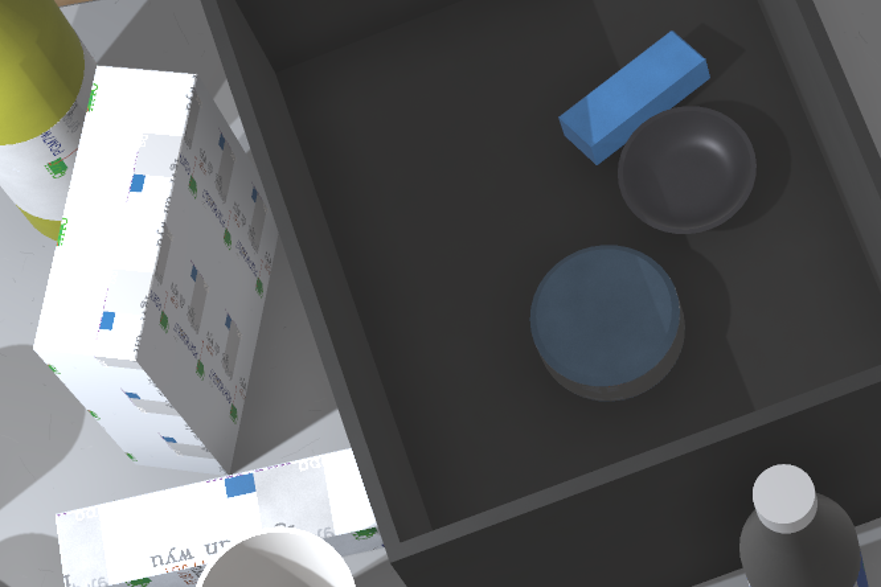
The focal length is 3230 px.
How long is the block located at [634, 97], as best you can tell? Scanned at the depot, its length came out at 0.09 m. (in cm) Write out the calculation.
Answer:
Physical span: about 9.0 cm (from the question)
Answer: 9.0 cm
